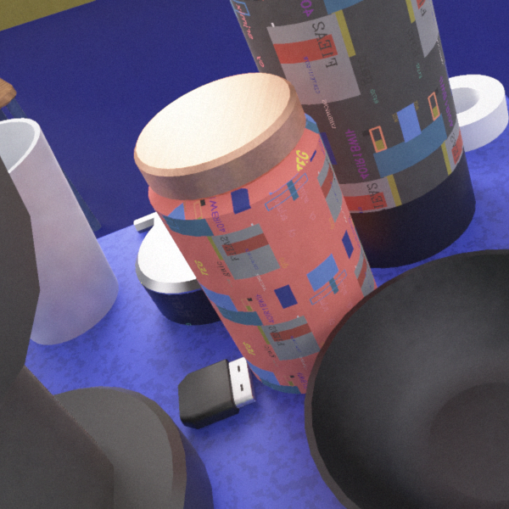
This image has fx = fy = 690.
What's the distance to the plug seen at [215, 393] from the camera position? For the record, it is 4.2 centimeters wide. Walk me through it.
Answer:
Physical size ≈ 4.2 cm, as given
Opposite edges: (179, 406), (251, 378)
Size in pixels = √((251 - 179)² + (406 - 378)²) = 77 px
Depth = focal length × physical size / size in pixels = 690 × 4.2 / 77 = 37.6 cm
